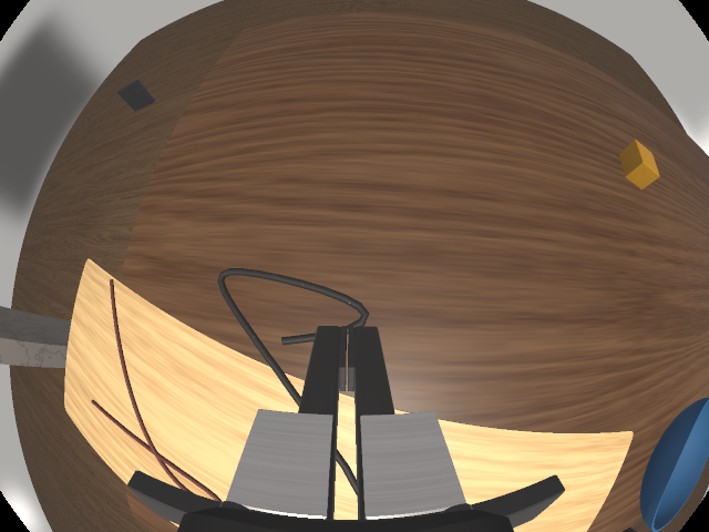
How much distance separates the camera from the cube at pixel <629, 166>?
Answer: approximately 6.1in
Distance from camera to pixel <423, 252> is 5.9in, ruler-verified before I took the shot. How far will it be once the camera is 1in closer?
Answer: 4.9in
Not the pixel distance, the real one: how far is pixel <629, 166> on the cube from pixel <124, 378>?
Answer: approximately 19.6in
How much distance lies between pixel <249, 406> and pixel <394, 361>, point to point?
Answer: approximately 3.6in
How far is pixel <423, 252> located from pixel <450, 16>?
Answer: approximately 95.2in
